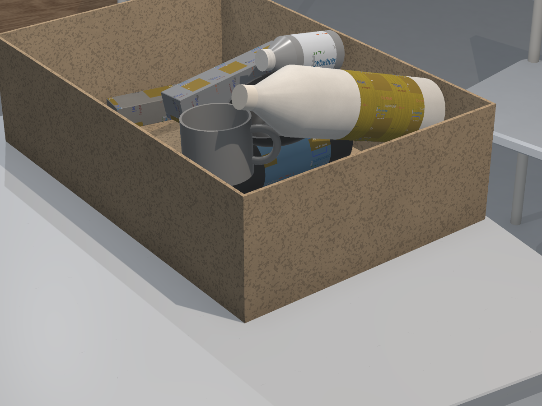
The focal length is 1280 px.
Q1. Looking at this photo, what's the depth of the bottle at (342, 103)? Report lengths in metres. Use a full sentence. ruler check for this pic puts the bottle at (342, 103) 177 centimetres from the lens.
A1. Relative to the camera, the bottle at (342, 103) sits at a depth of 1.77 m.

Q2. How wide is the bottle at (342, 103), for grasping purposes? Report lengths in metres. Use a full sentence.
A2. Edge to edge, the bottle at (342, 103) spans 0.1 m.

